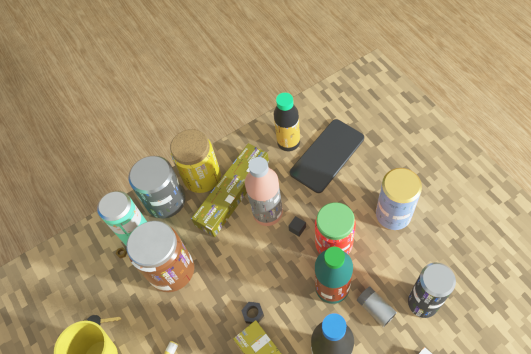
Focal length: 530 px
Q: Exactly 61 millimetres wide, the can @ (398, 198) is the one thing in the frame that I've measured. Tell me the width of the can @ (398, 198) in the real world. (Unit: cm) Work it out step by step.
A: Physical size = 6.1 cm (given)
So the width is 6.1 cm.
